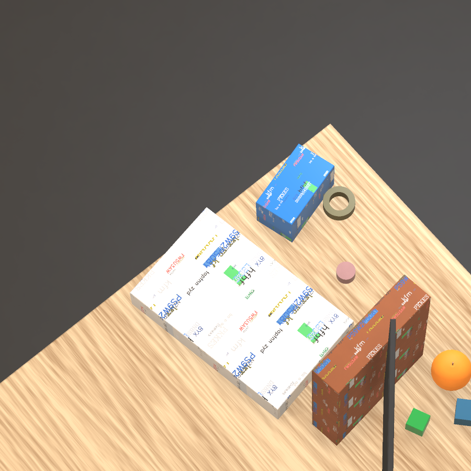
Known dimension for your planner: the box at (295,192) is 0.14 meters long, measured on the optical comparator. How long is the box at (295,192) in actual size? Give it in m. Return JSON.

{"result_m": 0.14}

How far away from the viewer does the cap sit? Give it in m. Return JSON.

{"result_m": 3.7}

